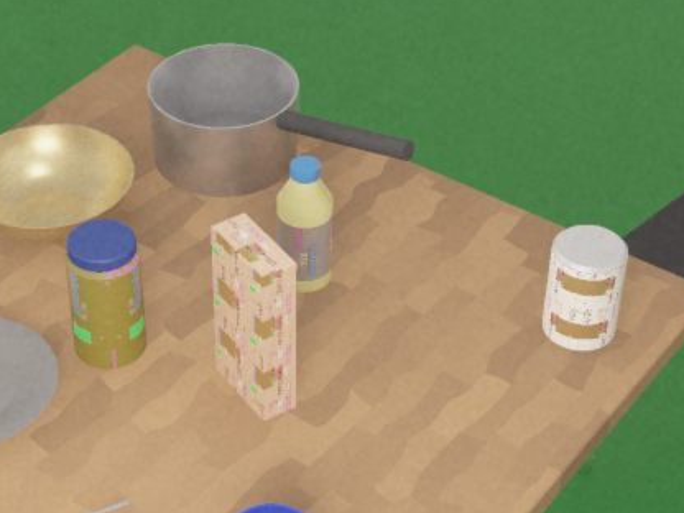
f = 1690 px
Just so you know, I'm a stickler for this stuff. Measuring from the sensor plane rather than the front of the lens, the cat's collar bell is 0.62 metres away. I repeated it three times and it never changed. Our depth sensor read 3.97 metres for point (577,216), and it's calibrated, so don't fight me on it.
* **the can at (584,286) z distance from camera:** 1.93 metres
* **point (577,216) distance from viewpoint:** 3.97 metres
